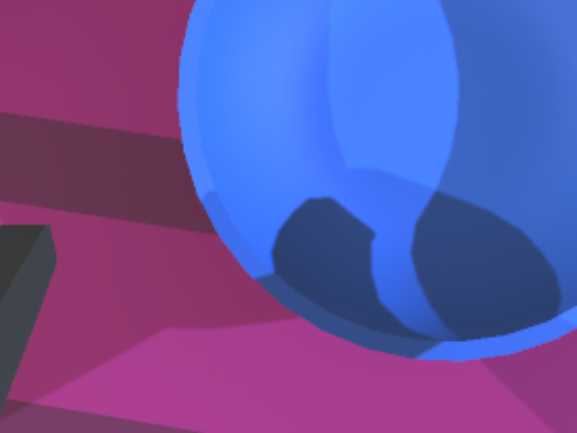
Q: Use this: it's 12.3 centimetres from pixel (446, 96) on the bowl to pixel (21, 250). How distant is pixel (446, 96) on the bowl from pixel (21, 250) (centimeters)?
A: 12.3 centimeters
